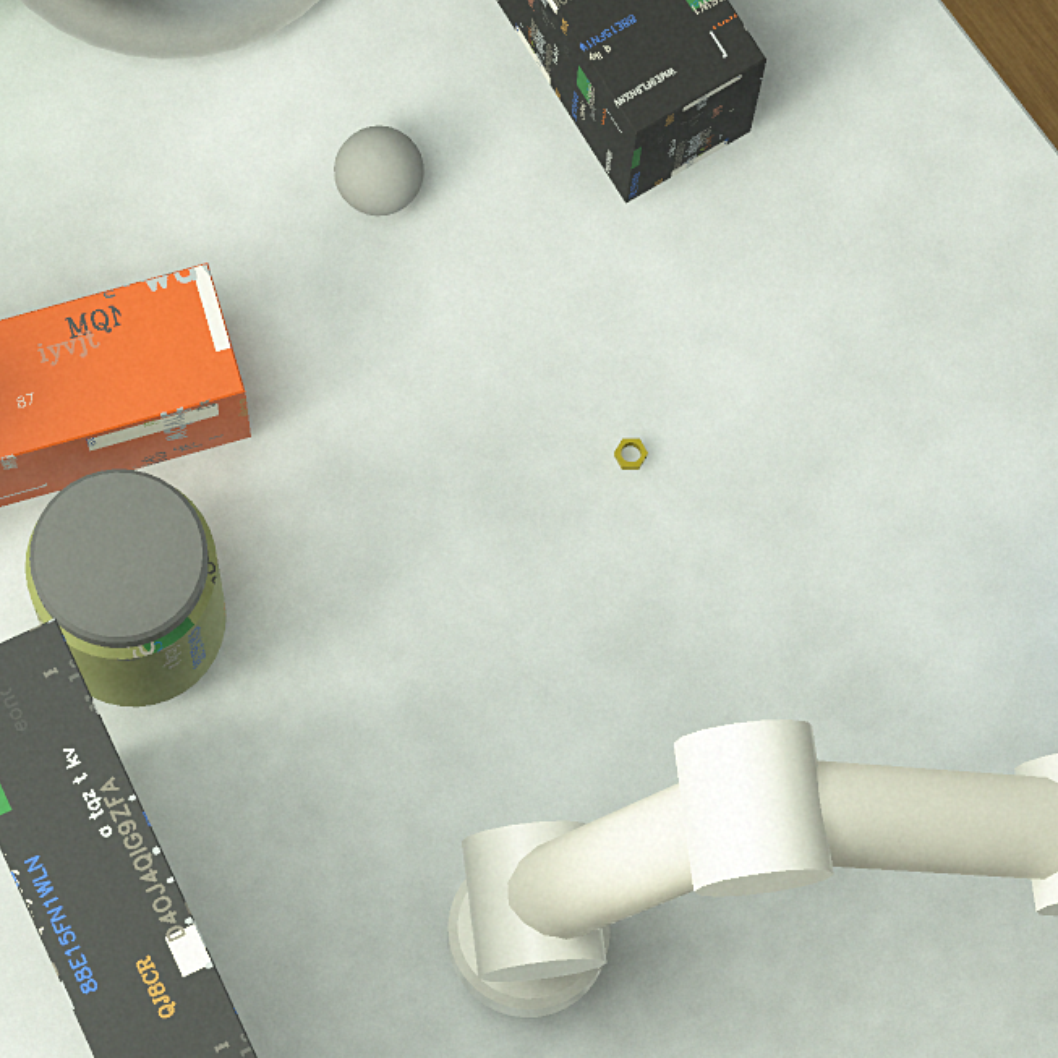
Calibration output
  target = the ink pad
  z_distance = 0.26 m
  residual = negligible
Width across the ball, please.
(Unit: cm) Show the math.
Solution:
Distance from the camera ≈ 211.6 cm
Opposite edges: (347, 202), (409, 140)
Apparent size = sqrt((409 - 347)^2 + (202 - 140)^2) = 88 px
Focal length ≈ 4820 px
Physical size = distance from the camera * apparent size / focal length = 211.6 * 88 / 4820 = 3.9 cm
